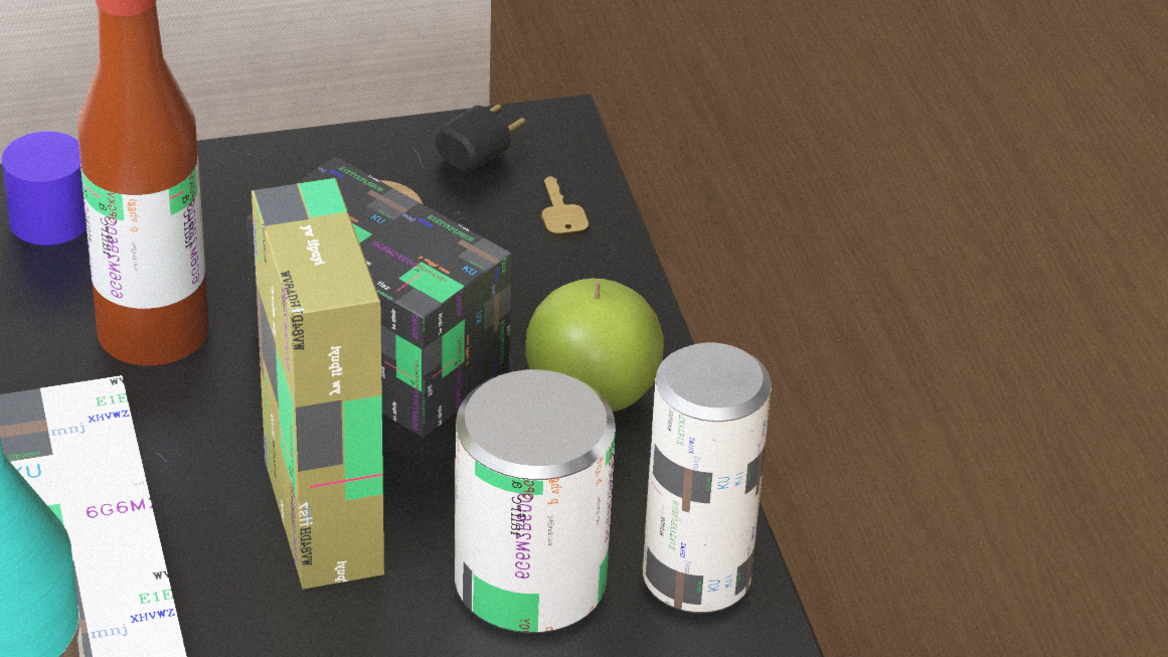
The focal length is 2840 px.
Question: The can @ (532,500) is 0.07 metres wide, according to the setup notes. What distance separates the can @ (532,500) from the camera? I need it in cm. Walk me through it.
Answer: True span ≈ 7.0 cm (your figure)
Opposite edges: (455, 499), (609, 502)
Span in the image = sqrt((609 - 455)^2 + (502 - 499)^2) = 154 px
Depth = focal length * true span / span in the image = 2840 * 7.0 / 154 = 129.1 cm
